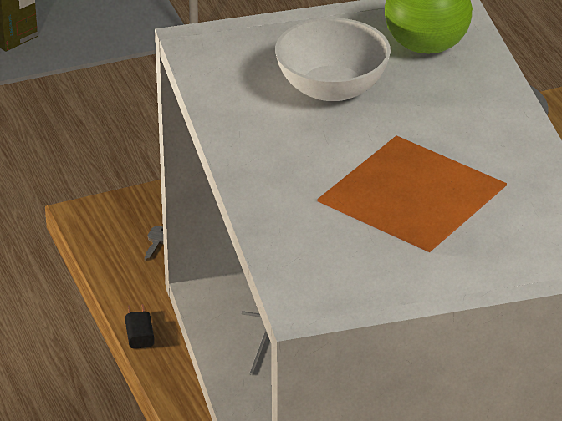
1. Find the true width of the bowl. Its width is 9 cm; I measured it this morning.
9 cm
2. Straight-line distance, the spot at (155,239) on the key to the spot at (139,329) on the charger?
14 cm
